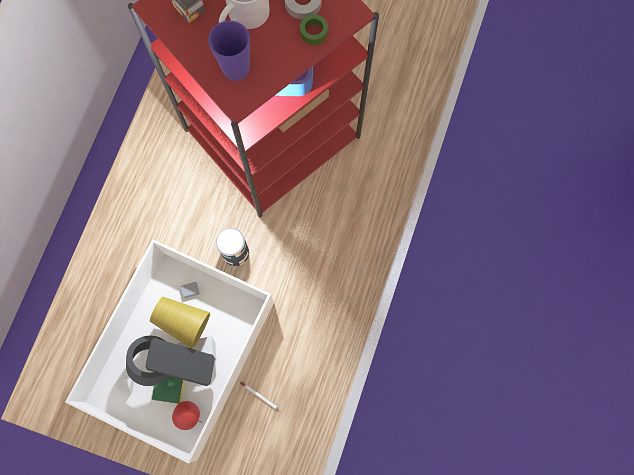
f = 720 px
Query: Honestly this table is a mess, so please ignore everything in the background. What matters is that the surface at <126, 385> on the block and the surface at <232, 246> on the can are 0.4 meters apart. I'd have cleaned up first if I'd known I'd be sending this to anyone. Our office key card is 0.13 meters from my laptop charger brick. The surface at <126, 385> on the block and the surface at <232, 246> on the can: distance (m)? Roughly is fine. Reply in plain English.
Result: The segment joining the surface at <126, 385> on the block and the surface at <232, 246> on the can has a length of 0.4 meters.
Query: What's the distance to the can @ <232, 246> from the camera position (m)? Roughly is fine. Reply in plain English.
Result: The depth of the can @ <232, 246> is 1.6 meters.
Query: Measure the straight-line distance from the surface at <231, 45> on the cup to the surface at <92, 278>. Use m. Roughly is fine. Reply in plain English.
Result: A straight line from the surface at <231, 45> on the cup to the surface at <92, 278> would be 0.8 meters long.
